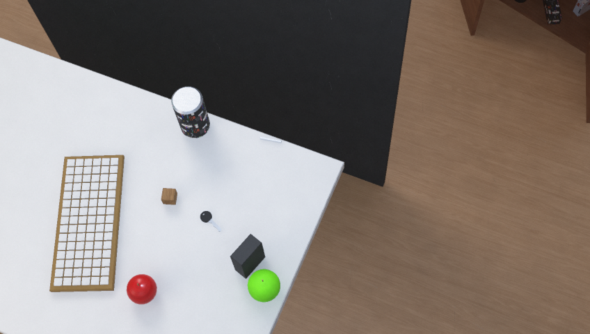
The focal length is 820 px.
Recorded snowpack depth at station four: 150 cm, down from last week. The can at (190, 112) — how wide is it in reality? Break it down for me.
Distance from the camera ≈ 171.8 cm
Edges: (176, 117), (205, 107)
Apparent size = √((205 - 176)² + (117 - 107)²) = 31 px
True size = distance from the camera × apparent size / focal length = 171.8 × 31 / 820 = 6.5 cm
